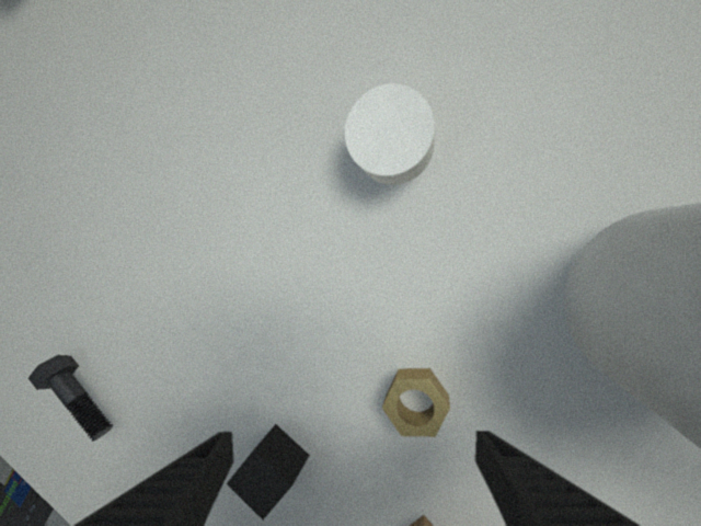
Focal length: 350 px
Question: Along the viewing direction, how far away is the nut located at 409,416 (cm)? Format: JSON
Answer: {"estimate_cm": 16.1}

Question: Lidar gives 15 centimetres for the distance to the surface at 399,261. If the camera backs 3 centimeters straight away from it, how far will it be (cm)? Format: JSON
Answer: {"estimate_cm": 18}

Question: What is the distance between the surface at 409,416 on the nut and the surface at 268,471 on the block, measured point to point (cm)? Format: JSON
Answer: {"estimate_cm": 6.2}

